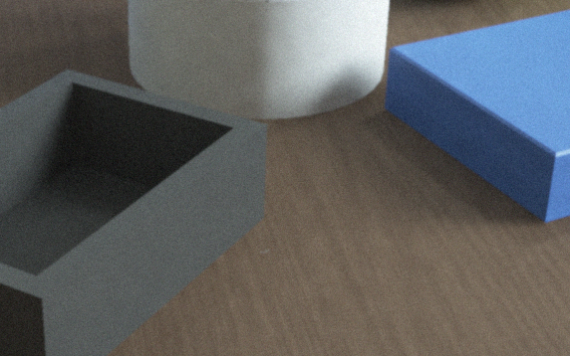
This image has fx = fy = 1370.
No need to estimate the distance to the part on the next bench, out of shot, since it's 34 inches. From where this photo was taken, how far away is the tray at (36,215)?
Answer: Roughly 14.8 inches.
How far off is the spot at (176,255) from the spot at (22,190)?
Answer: Roughly 2.4 inches.
